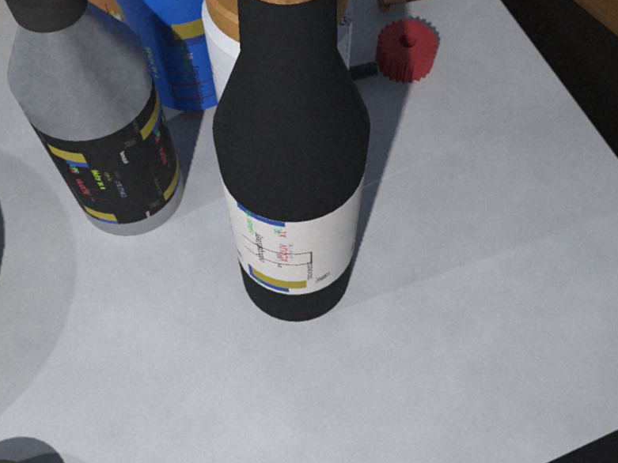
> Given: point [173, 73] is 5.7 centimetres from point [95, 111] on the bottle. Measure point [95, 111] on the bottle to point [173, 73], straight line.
5.7 centimetres
